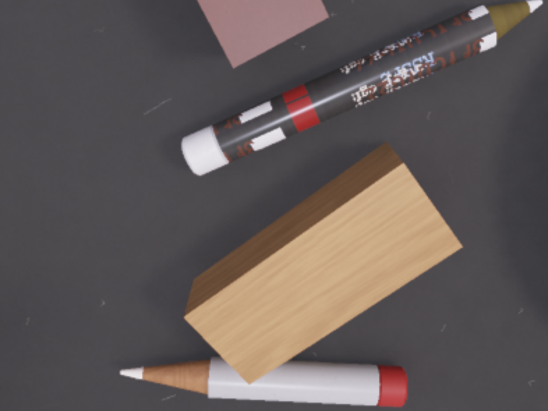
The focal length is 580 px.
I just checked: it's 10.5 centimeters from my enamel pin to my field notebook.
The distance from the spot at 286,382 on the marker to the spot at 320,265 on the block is 6.1 centimeters.
